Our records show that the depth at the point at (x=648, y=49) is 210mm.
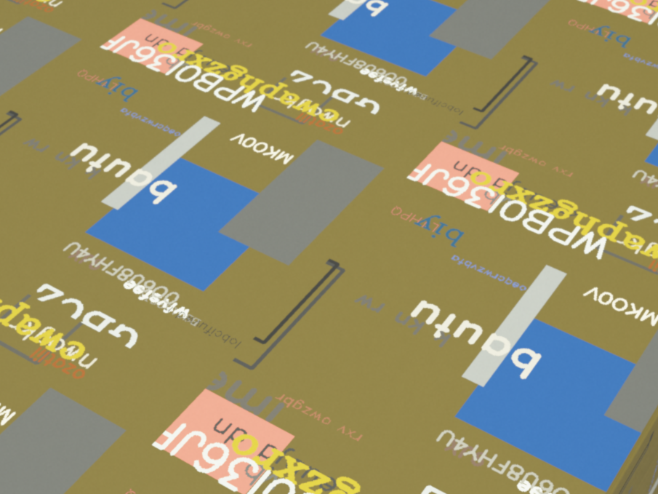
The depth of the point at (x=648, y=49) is 210mm.
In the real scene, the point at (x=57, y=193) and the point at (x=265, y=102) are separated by 36mm, point to point.
